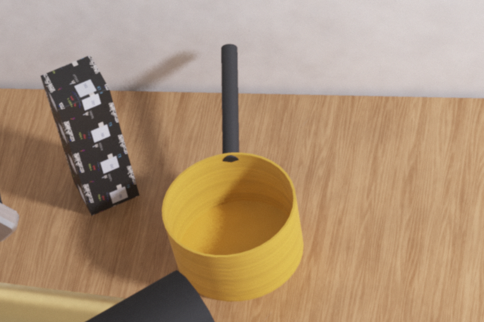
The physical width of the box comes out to 0.08 meters.
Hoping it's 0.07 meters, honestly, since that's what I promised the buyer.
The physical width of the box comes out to 0.08 meters.
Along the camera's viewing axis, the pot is 3.03 meters out.
